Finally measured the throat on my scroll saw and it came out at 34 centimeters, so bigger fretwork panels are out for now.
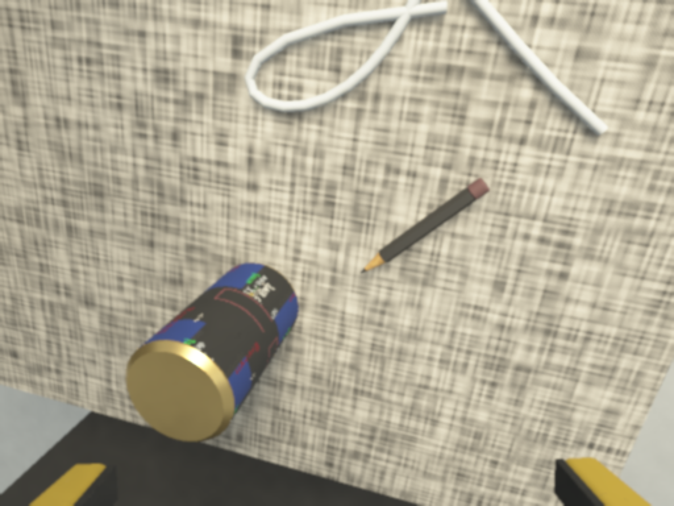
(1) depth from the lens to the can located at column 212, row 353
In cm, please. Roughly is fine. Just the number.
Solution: 25
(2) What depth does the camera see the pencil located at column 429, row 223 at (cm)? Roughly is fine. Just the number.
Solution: 30
